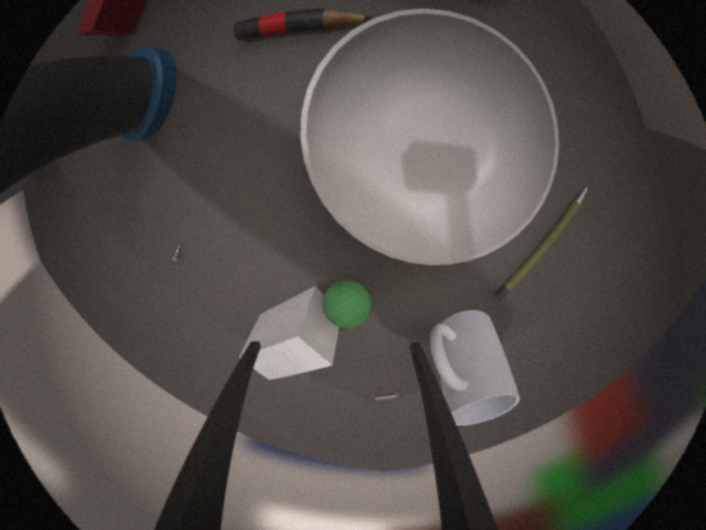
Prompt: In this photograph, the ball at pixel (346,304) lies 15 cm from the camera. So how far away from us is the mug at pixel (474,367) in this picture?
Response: 14 cm.

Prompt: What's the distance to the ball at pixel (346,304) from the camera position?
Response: 15 cm.

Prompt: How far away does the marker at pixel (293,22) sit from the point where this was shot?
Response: 7.4 cm.

